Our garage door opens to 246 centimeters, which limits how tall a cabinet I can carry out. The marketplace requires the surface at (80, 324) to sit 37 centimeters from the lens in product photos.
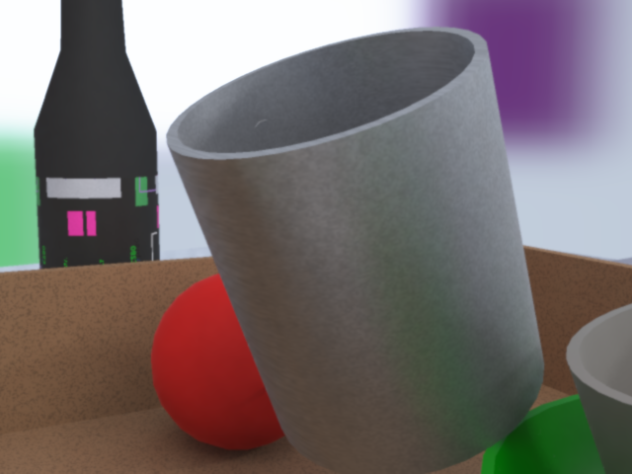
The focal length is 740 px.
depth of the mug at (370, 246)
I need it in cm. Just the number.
16.1

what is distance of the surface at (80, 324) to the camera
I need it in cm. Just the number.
34.1

